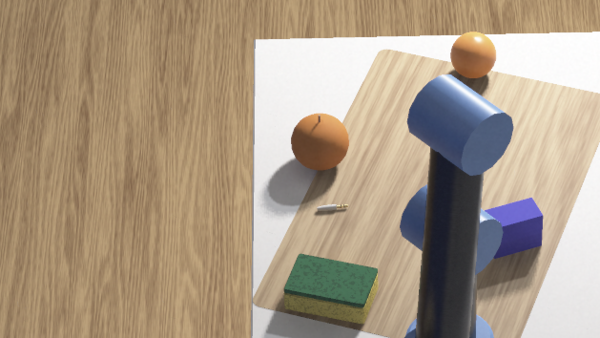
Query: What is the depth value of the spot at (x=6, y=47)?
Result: 15.9 ft
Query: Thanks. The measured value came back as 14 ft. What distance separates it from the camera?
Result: 14 ft
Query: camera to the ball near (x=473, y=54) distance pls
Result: 9.8 ft
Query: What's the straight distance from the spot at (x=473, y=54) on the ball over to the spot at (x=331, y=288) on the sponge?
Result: 1.2 ft
